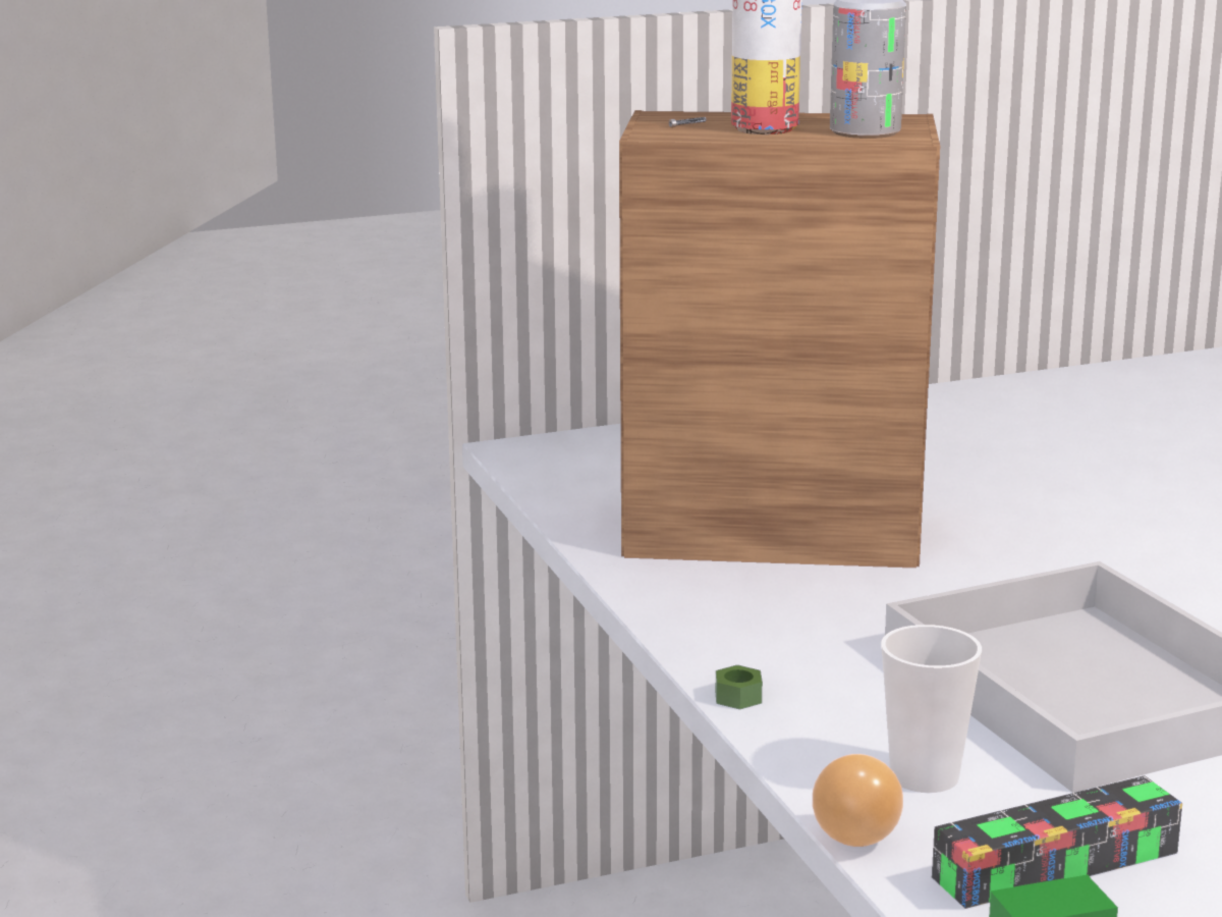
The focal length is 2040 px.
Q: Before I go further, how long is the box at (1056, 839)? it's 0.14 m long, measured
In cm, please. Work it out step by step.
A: Real span = 14.0 cm (your figure)
Answer: 14.0 cm
